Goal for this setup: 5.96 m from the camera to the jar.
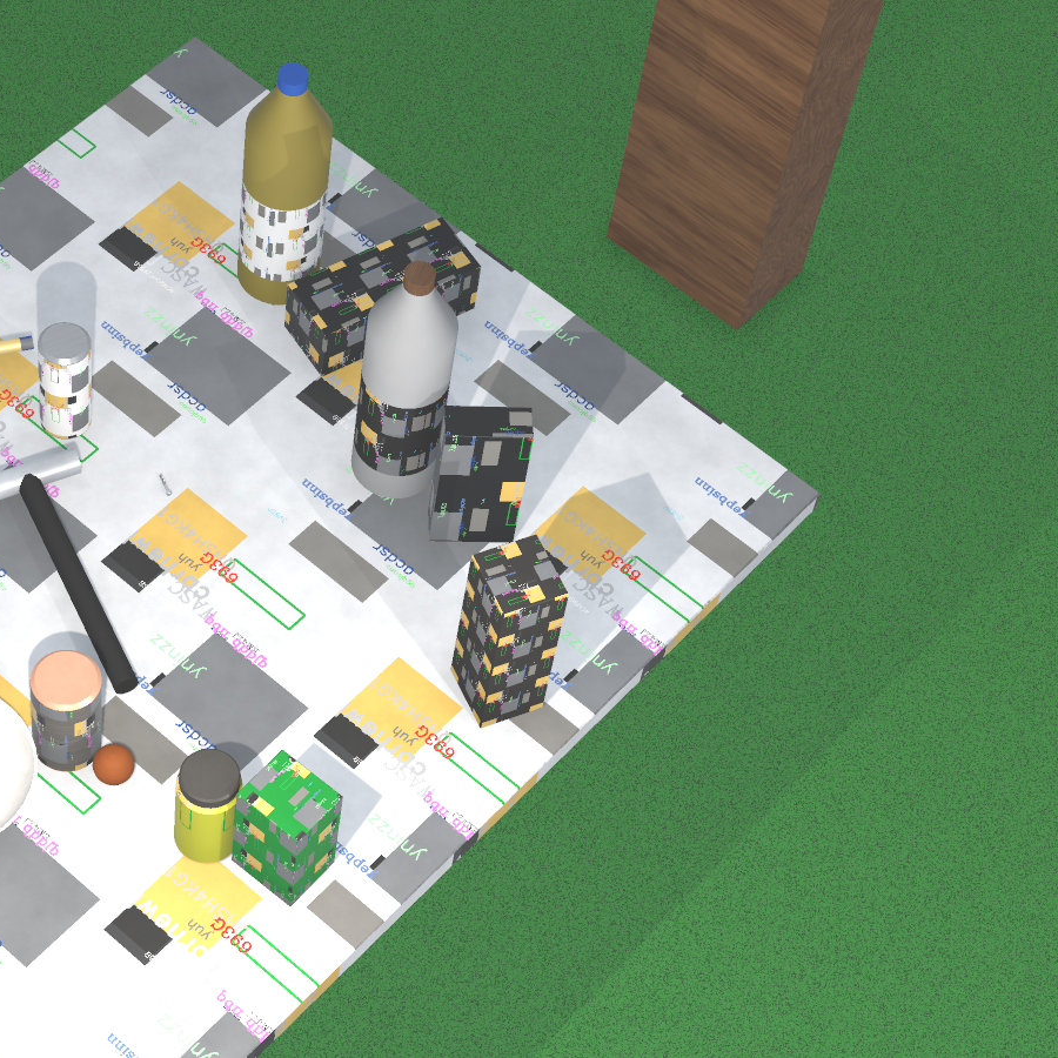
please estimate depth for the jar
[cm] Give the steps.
Real size ≈ 5.3 cm
Edges: (175, 801), (234, 809)
Size in pixels = √((234 - 175)² + (809 - 801)²) = 60 px
Focal length ≈ 3040 px
Depth = focal length × real size / size in pixels = 3040 × 5.3 / 60 = 268.5 cm
